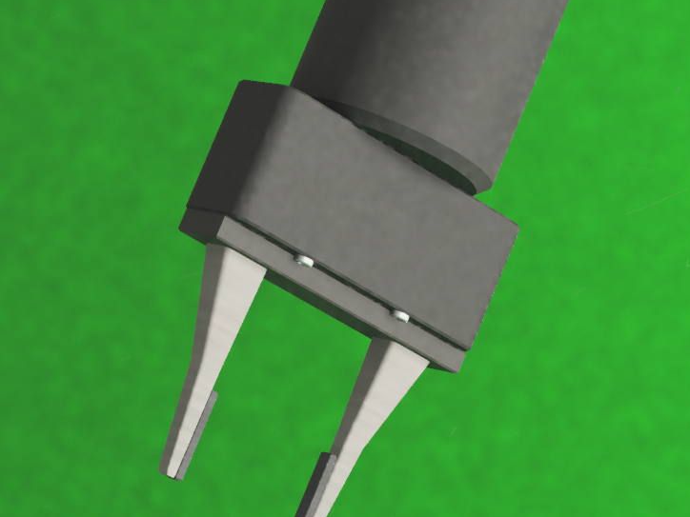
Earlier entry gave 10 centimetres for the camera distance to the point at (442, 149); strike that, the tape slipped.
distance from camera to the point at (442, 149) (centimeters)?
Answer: 90.9 centimetres
